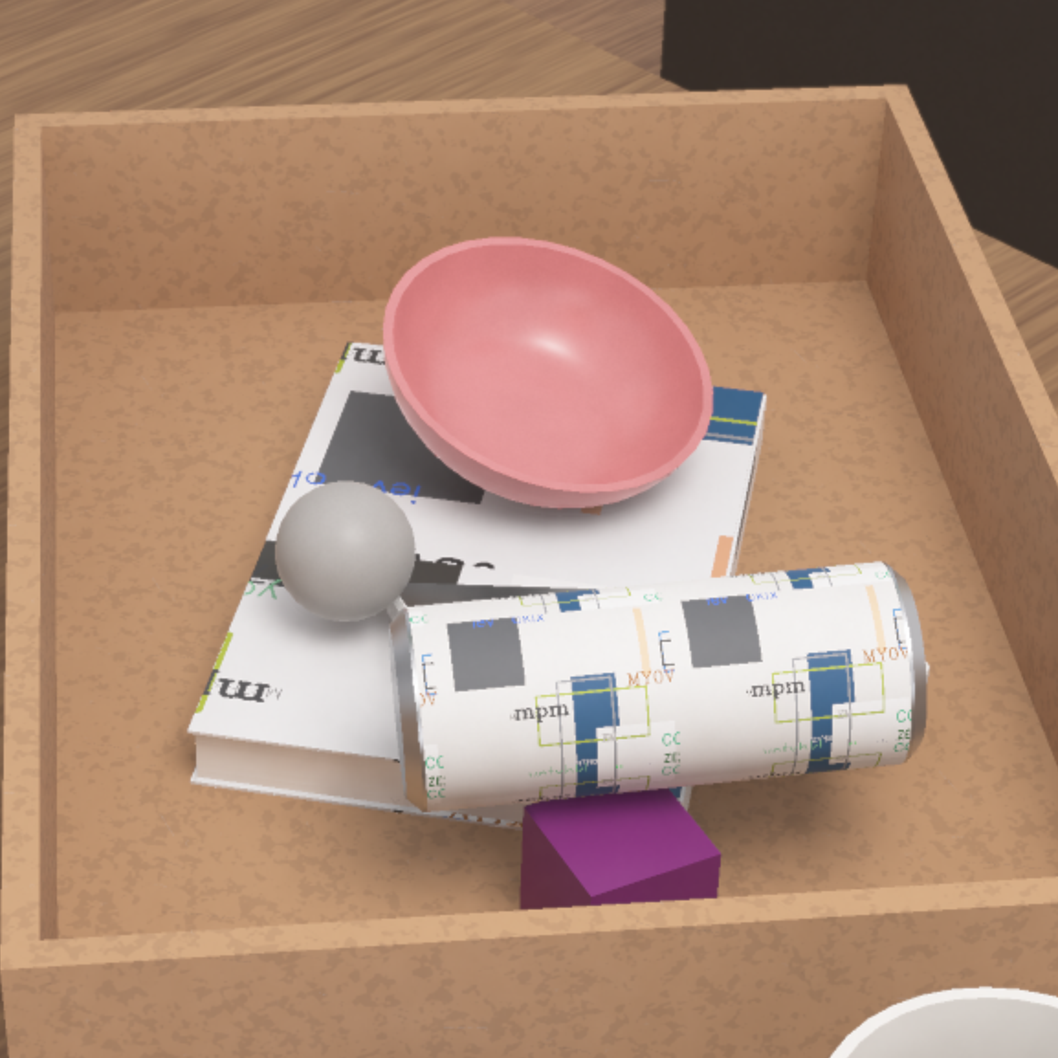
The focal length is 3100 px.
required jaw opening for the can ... 52mm
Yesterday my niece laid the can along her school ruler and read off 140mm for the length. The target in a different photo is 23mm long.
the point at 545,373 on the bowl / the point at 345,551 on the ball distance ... 147mm
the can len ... 140mm
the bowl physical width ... 104mm
